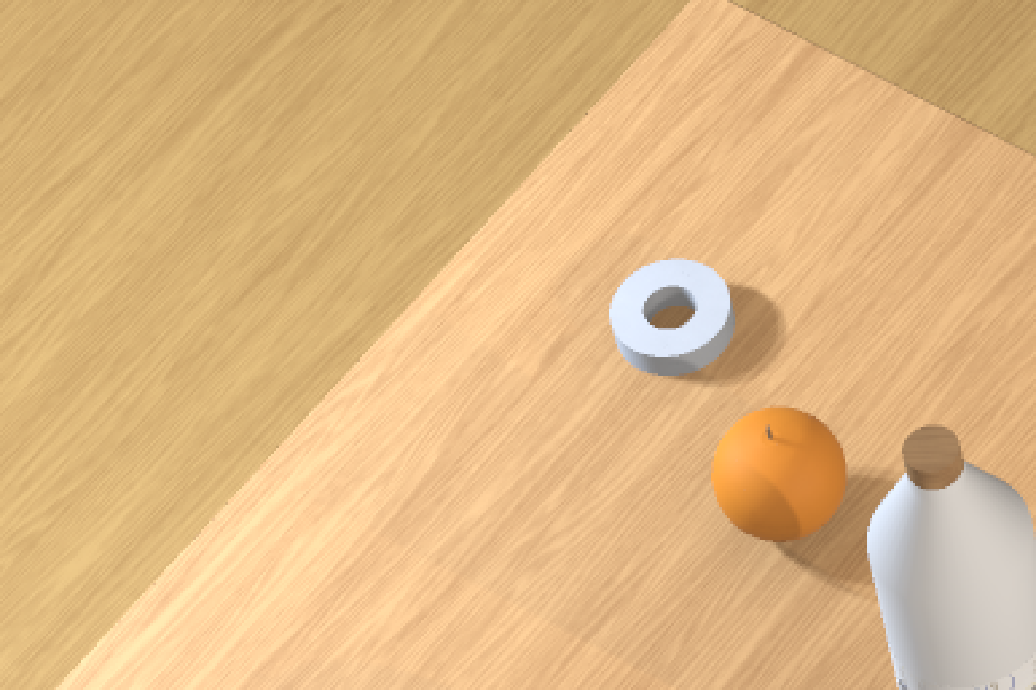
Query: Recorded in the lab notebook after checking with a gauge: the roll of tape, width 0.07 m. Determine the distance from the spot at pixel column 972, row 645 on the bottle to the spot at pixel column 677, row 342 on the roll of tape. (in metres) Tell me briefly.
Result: Straight line: 0.44 m.
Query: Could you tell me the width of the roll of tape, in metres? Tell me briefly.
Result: 0.07 m wide.
